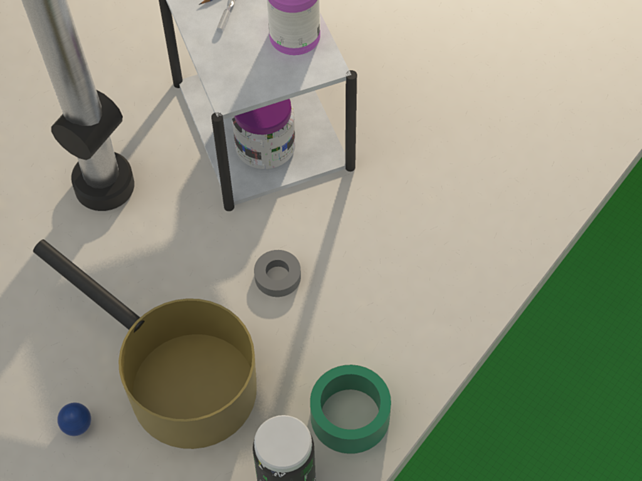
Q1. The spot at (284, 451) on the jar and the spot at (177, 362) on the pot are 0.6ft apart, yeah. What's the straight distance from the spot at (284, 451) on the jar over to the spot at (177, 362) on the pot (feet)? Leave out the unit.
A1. 0.6

